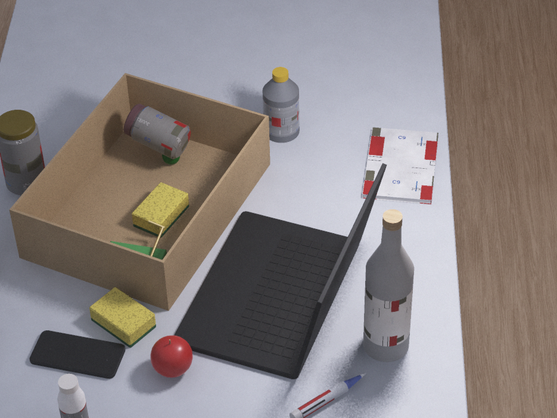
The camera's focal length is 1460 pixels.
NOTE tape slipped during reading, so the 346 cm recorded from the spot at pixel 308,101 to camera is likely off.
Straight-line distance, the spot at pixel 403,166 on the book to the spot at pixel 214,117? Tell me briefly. Approximately 36 cm.
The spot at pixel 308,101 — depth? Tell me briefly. Estimated at 286 cm.
